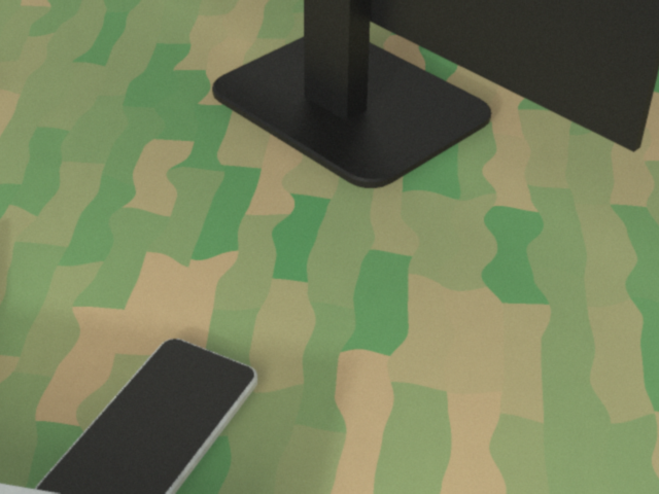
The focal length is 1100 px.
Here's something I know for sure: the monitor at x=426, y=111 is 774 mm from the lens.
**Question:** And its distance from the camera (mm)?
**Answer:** 774 mm

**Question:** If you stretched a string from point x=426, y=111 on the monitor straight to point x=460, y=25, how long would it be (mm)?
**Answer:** 110 mm

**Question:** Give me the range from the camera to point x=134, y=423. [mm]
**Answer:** 556 mm

